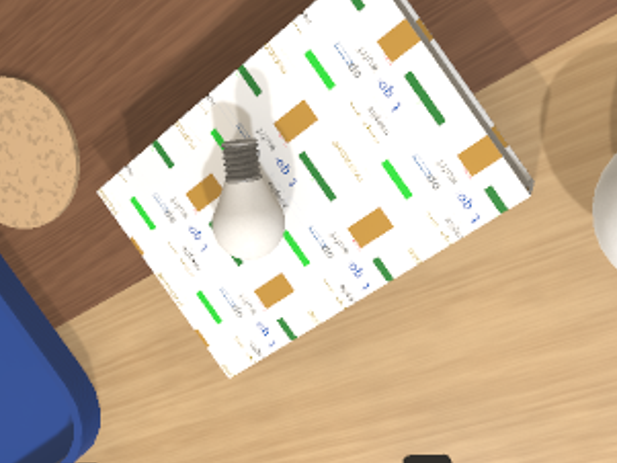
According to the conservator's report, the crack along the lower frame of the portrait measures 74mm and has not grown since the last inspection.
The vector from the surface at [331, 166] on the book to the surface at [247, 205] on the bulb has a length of 43mm.
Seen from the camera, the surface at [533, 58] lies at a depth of 339mm.
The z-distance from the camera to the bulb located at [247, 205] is 329mm.
